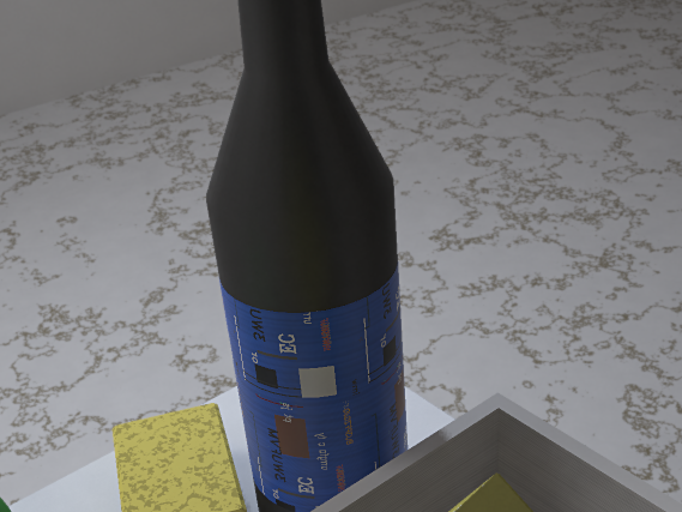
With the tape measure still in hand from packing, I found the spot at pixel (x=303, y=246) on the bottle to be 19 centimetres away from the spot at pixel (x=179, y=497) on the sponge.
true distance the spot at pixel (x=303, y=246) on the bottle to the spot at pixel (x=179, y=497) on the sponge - 19 centimetres.
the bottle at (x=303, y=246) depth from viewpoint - 42 centimetres.
